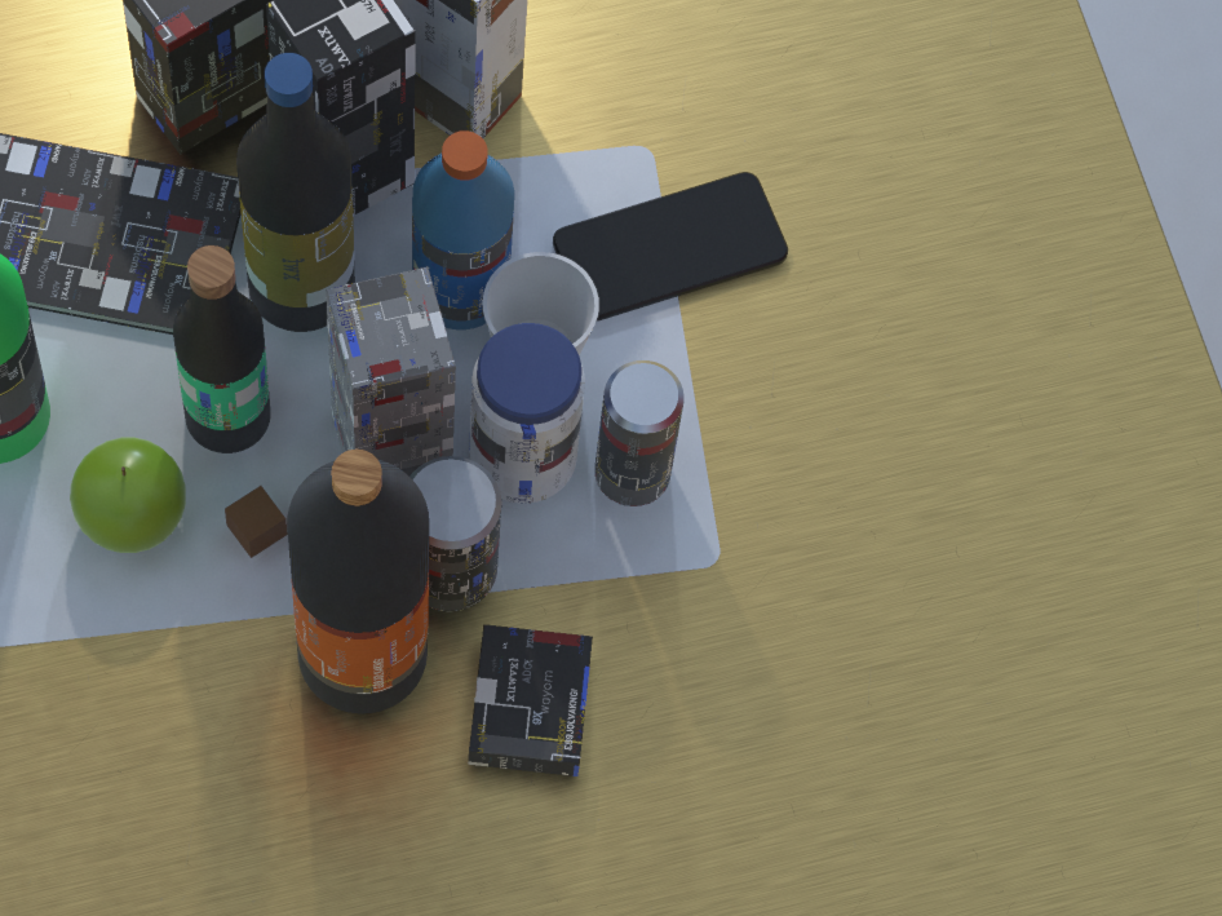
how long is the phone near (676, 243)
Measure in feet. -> 0.5
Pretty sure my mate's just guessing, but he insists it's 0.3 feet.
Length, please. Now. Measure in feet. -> 0.5
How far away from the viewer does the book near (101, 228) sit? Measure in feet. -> 8.1
